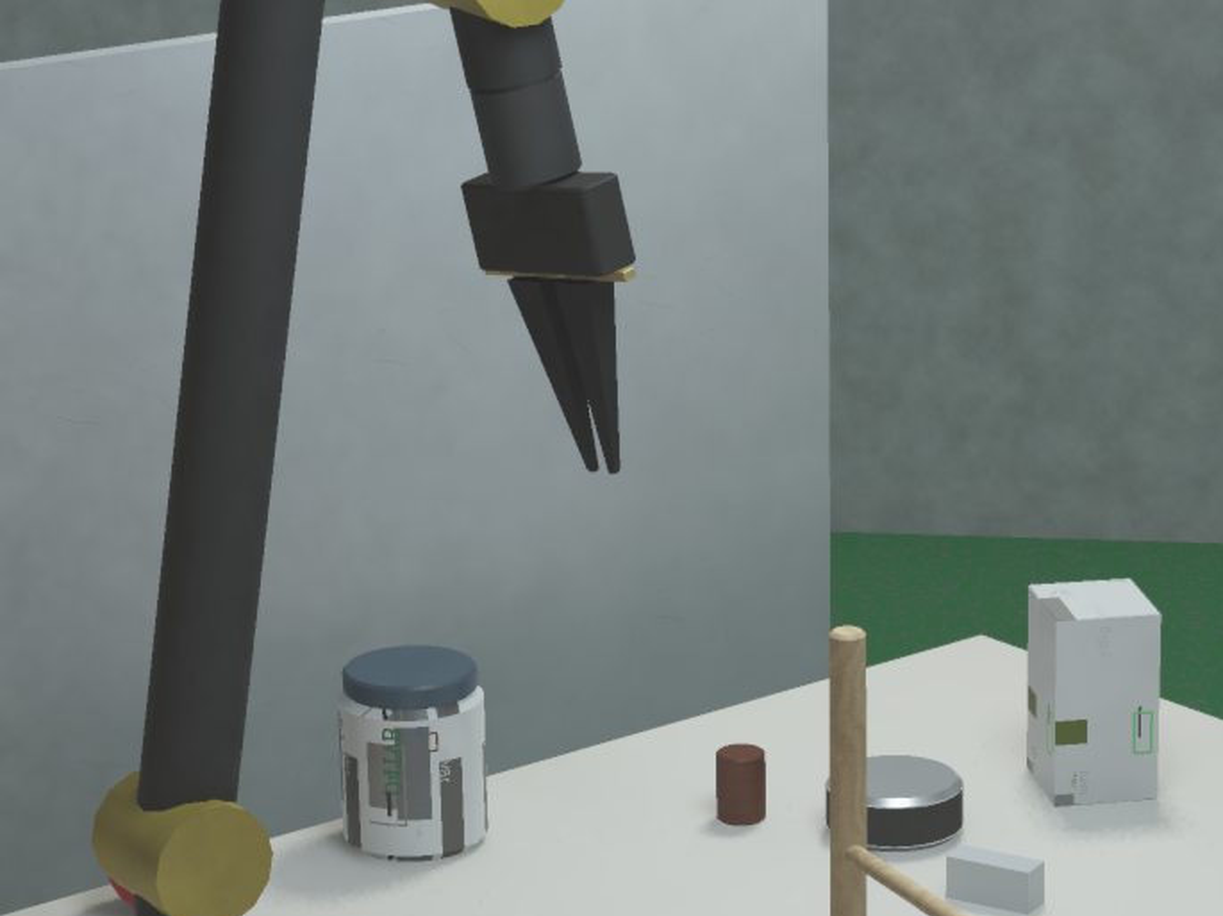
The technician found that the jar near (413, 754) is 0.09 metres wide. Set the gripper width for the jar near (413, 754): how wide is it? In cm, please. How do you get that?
Actual span = 9.0 cm, as given
No estimate is needed, so the answer is 9.0 cm.
